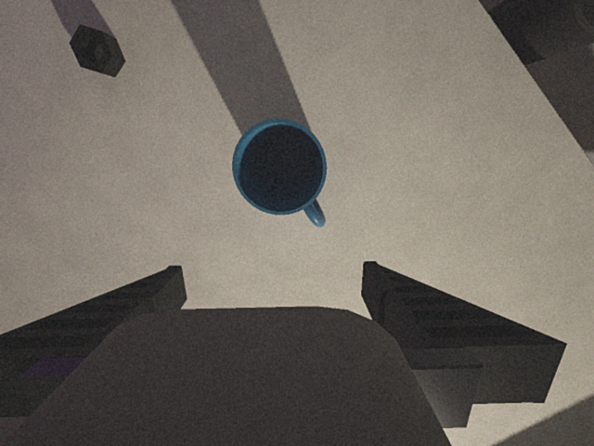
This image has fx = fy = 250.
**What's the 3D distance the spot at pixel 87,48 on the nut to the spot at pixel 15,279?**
0.357 meters.

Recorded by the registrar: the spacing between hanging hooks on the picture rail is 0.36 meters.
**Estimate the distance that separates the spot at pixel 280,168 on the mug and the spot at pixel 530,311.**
0.418 meters.

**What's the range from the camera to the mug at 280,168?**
0.304 meters.

